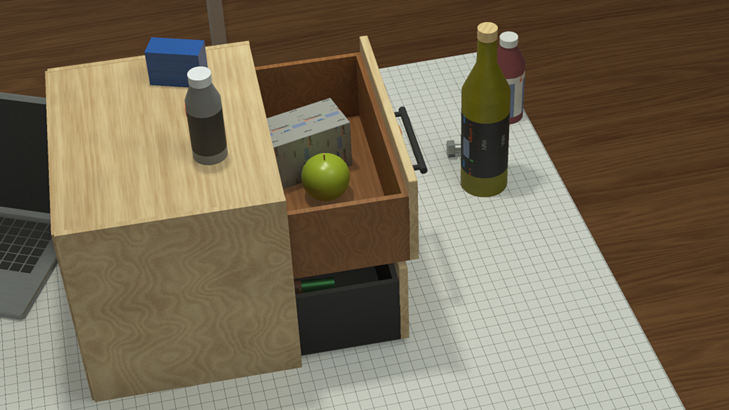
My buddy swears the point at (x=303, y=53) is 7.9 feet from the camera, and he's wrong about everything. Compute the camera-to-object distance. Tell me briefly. Roughly 13.5 feet from the viewpoint.
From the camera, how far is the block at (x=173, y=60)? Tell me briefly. Looks like 6.4 feet.
